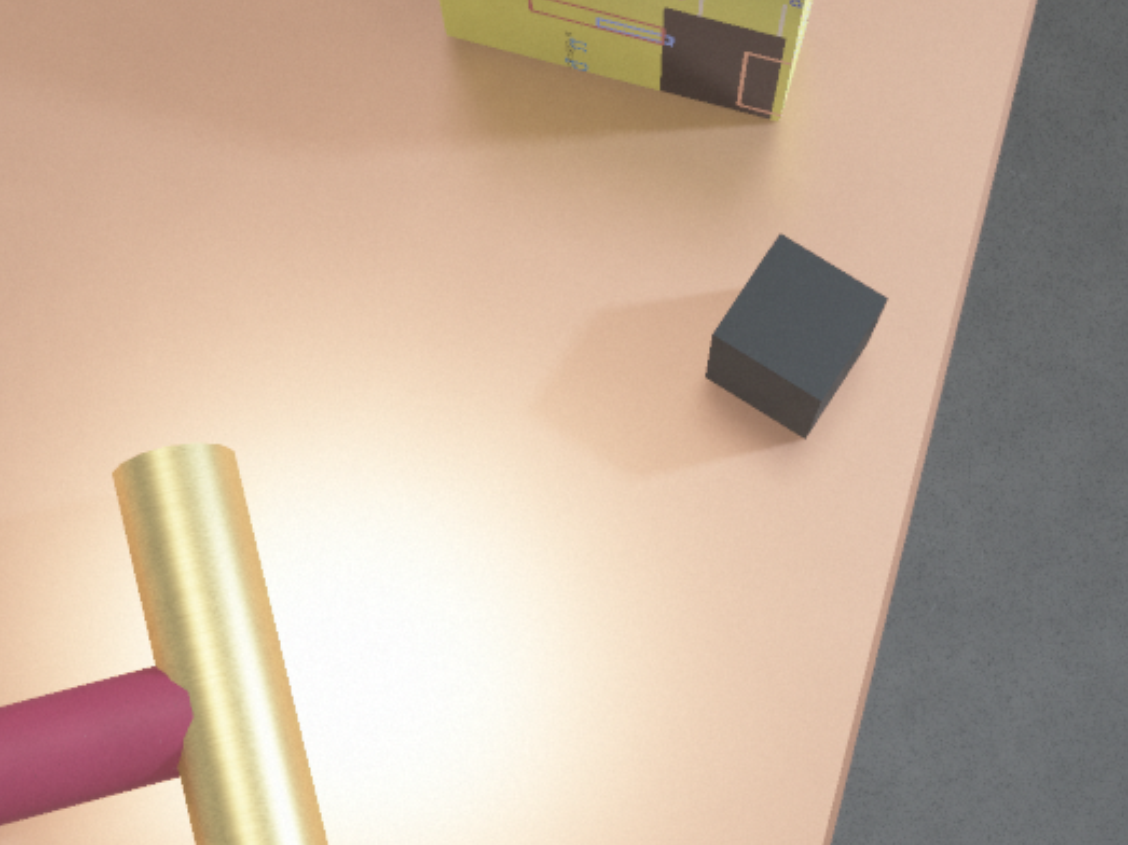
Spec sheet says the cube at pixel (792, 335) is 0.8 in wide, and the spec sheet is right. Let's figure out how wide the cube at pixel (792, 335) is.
0.8 in
